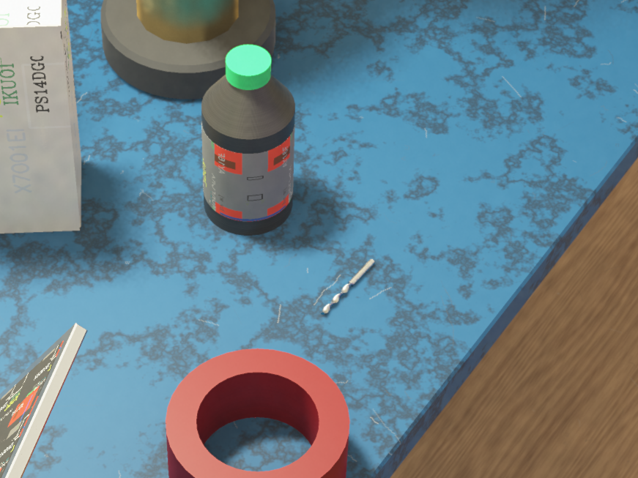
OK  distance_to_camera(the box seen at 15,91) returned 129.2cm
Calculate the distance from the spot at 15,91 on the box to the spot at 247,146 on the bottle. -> 16.7cm
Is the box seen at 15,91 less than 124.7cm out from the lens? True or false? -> false
